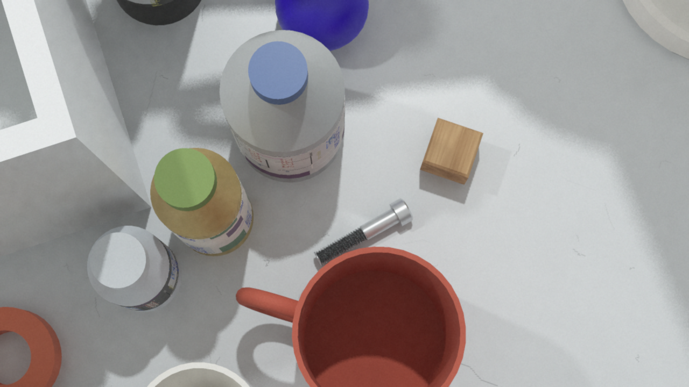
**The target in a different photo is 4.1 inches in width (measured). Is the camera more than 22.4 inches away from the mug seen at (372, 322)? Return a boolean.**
true

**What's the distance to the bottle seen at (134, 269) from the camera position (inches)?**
roughly 26.6 inches

